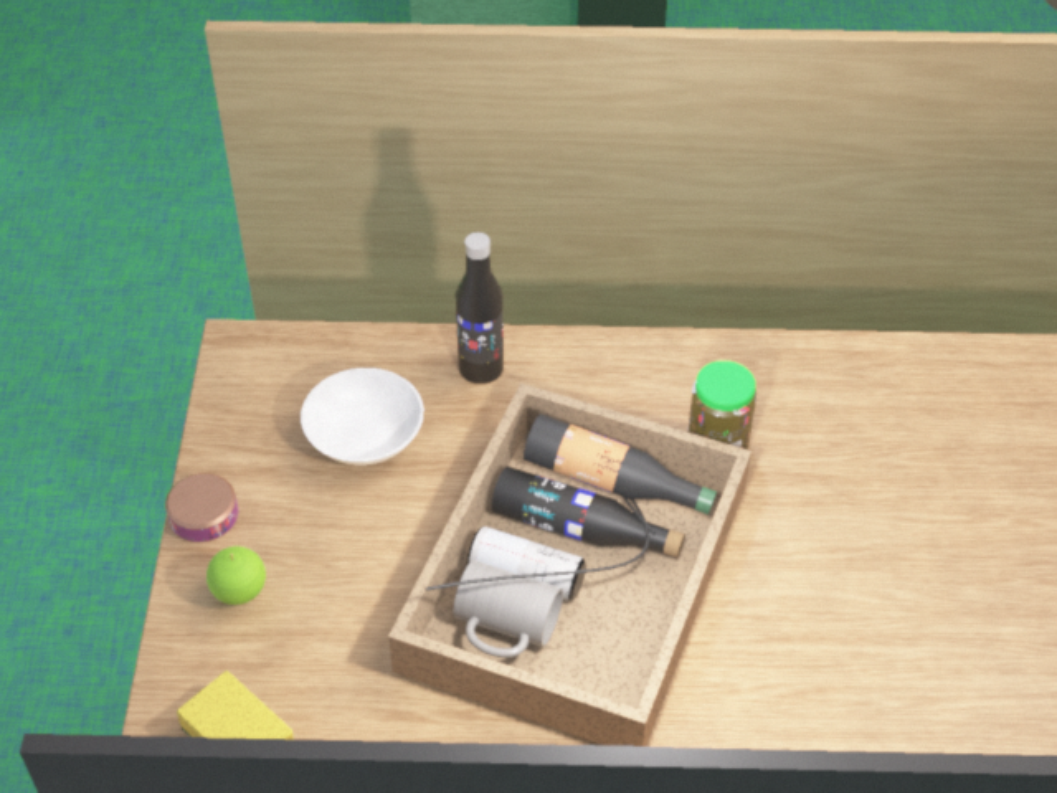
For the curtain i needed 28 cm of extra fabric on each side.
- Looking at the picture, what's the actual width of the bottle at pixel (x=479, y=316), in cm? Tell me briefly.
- Around 6 cm, I'd say.
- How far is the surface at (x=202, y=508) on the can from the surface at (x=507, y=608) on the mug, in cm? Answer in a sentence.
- I'd say 41 cm.
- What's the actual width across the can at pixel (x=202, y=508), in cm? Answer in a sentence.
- That'd be about 8 cm.
